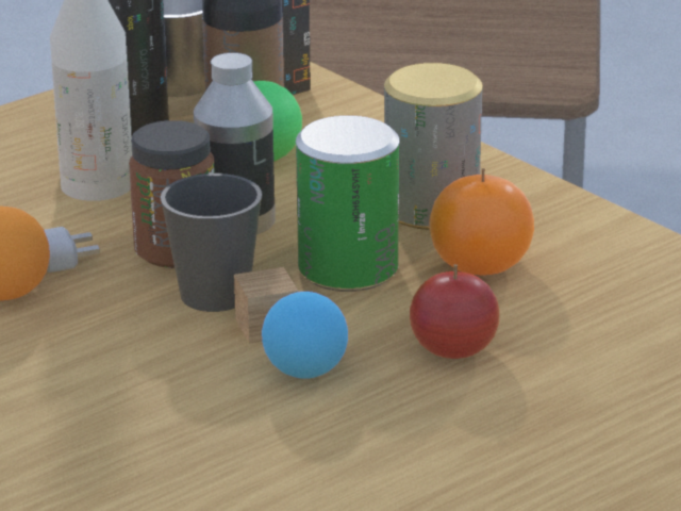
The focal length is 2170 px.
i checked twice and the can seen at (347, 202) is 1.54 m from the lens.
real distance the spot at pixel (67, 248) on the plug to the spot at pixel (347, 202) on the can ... 0.22 m
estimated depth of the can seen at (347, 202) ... 1.54 m
